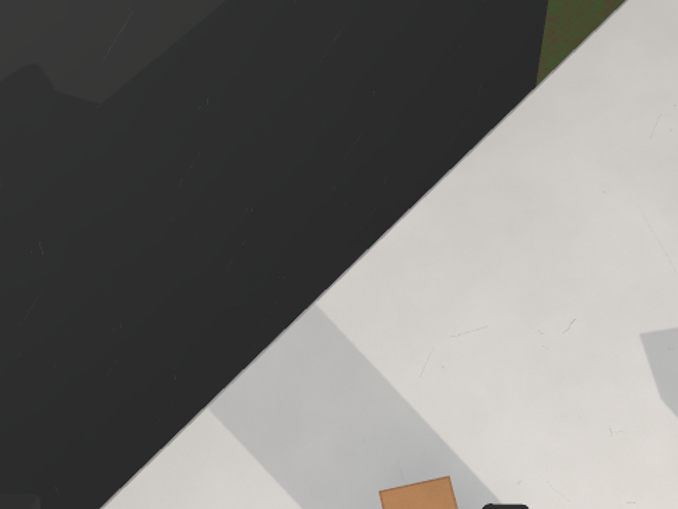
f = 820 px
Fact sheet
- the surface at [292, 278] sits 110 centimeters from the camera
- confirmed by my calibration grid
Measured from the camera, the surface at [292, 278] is 110 centimeters away.
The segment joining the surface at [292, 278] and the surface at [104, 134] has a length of 48 centimeters.
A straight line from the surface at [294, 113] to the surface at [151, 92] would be 21 centimeters long.
